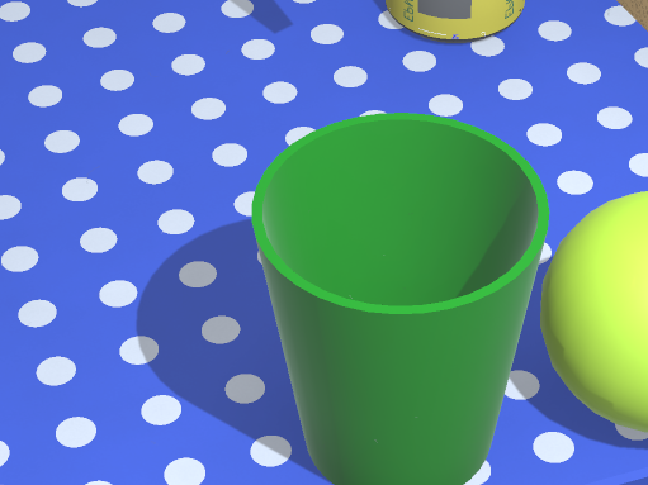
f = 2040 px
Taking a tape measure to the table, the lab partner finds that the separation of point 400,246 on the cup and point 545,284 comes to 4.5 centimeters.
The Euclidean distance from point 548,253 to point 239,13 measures 17.2 centimeters.
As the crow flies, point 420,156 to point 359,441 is 8.5 centimeters.
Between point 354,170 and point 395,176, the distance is 1.3 centimeters.
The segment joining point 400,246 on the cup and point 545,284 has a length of 4.5 centimeters.
